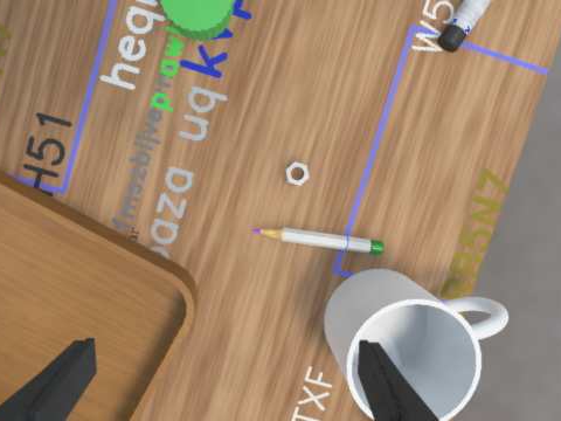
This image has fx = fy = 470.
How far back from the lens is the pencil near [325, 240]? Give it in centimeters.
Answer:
About 36.1 centimetres
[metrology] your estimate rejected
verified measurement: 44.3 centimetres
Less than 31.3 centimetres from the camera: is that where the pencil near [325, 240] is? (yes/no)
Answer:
No
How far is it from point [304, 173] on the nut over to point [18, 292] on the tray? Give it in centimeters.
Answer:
About 29 centimetres
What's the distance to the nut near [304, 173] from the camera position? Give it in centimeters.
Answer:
About 43.7 centimetres
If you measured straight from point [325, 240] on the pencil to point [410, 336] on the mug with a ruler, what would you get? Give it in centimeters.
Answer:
About 13.1 centimetres
